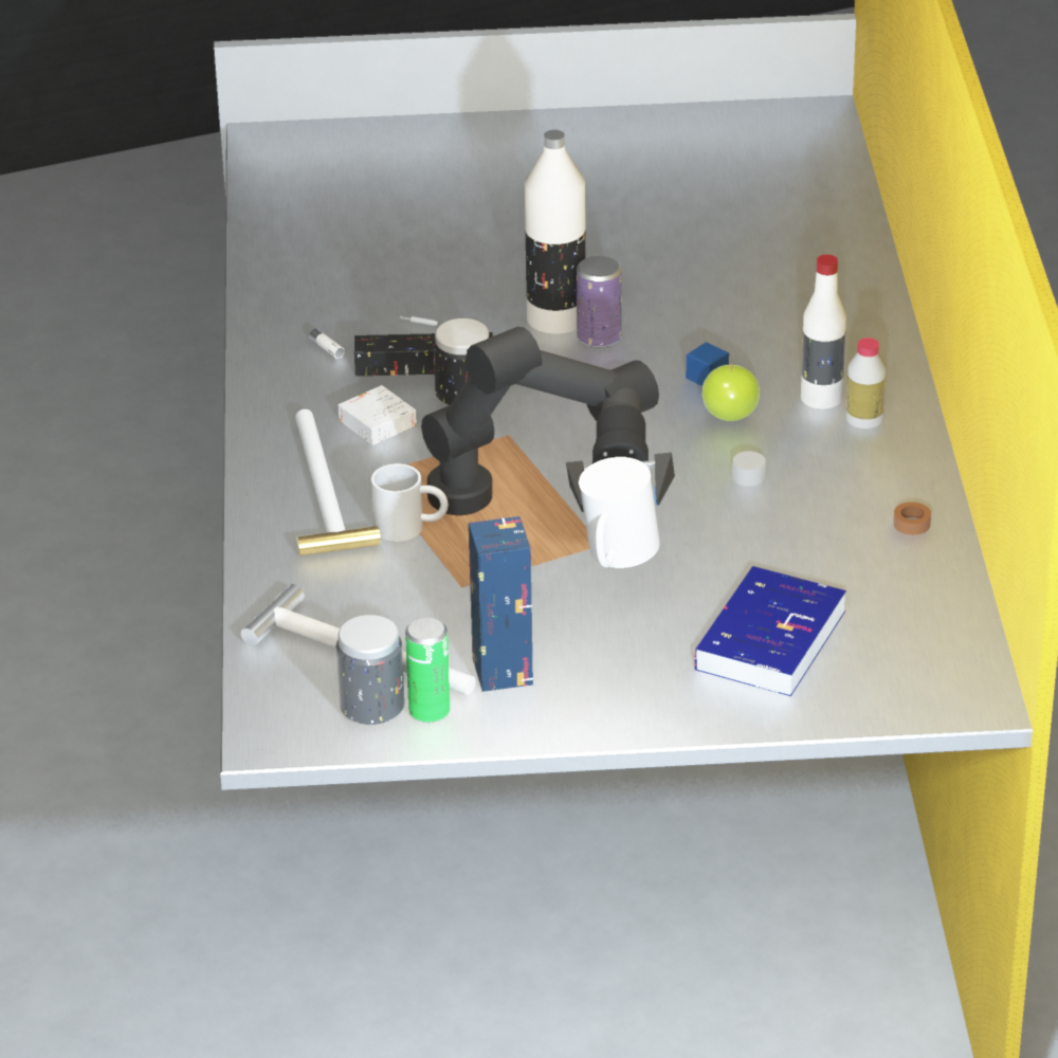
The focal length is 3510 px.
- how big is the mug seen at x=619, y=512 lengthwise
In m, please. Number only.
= 0.14
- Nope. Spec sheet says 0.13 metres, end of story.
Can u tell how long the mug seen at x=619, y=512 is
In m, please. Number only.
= 0.13
